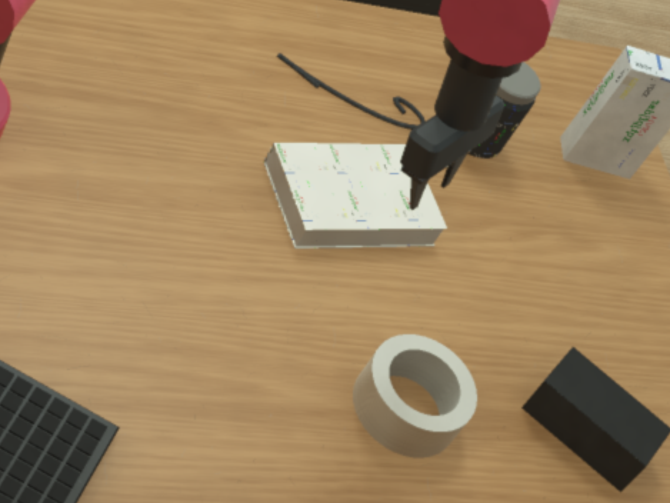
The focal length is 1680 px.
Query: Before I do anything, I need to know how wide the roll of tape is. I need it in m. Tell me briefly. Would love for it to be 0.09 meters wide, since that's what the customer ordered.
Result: Somewhere near 0.11 meters.
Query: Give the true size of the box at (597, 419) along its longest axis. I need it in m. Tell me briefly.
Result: Roughly 0.13 meters at its longest.
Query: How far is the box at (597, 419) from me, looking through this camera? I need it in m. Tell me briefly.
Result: The depth is 1.67 meters.
